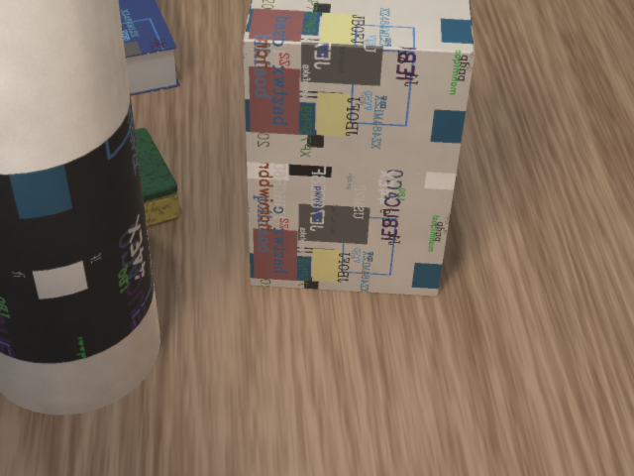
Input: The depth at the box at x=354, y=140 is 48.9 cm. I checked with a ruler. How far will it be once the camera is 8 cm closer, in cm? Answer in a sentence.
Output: It works out to 40.9 cm.
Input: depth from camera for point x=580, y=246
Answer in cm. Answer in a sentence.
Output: The distance from the camera to point x=580, y=246 is 59.1 cm.
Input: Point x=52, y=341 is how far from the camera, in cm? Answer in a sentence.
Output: The distance between the lens and point x=52, y=341 is 46.3 cm.
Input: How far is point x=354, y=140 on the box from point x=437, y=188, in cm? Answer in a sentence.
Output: The 3D distance between point x=354, y=140 on the box and point x=437, y=188 comes to 5 cm.
